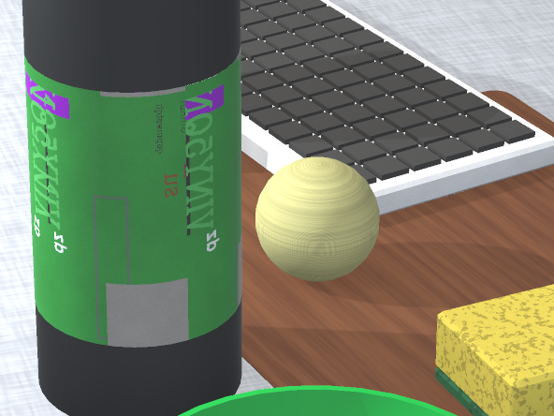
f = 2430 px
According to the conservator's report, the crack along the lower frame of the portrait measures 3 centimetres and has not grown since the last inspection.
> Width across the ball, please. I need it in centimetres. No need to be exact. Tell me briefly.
The ball measures 6 centimetres across.
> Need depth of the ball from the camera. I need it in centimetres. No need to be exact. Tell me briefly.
Along the camera's viewing axis, the ball is 109 centimetres out.
